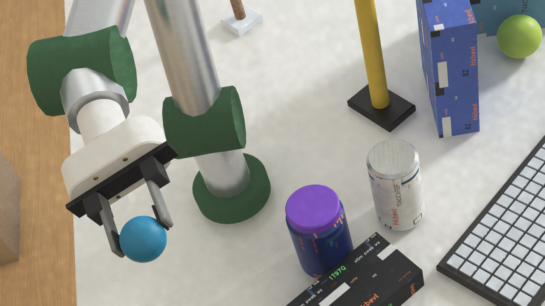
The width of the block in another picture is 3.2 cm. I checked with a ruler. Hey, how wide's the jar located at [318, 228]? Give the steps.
Distance from the camera ≈ 99.9 cm
Edges: (292, 239), (346, 220)
Size in the image = √((346 - 292)² + (239 - 220)²) = 57 px
Focal length ≈ 800 px
Actual size = distance from the camera · size in the image / focal length = 99.9 · 57 / 800 = 7.1 cm
